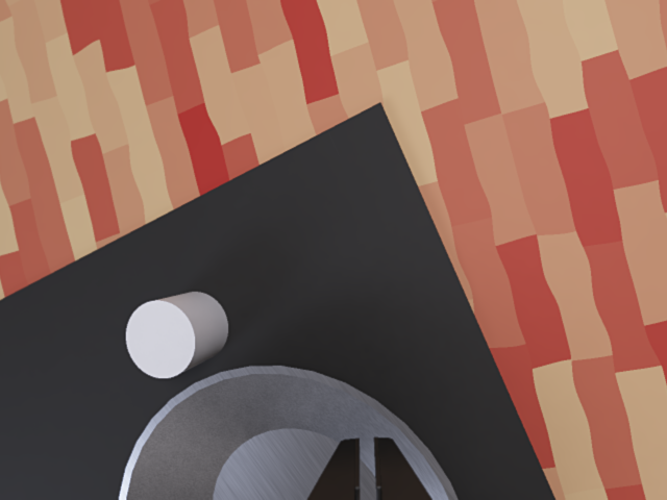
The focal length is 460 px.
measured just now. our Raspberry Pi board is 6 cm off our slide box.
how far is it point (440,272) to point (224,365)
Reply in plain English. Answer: Measured point to point, point (440,272) and point (224,365) are 10 cm apart.
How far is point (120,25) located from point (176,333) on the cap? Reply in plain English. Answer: Measured in 3D, the distance from point (176,333) on the cap to point (120,25) is 13.6 cm.
